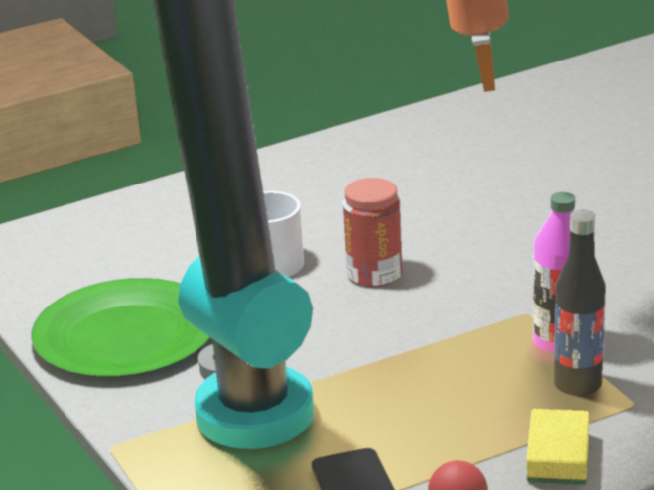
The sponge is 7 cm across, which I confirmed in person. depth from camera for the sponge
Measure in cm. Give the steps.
Actual span ≈ 7.0 cm (as stated)
Edge pixels: (528, 445), (587, 448)
Apparent span = √((587 - 528)² + (448 - 445)²) = 59 px
Focal length ≈ 1730 px
Depth = focal length × actual span / apparent span = 1730 × 7.0 / 59 = 205.3 cm
